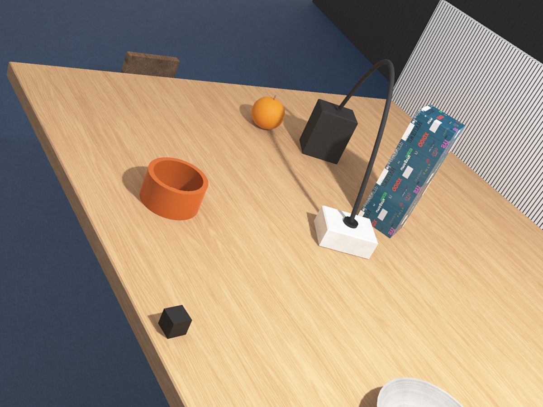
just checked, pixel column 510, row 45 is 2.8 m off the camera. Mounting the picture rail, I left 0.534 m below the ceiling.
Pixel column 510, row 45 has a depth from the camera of 2.8 m.
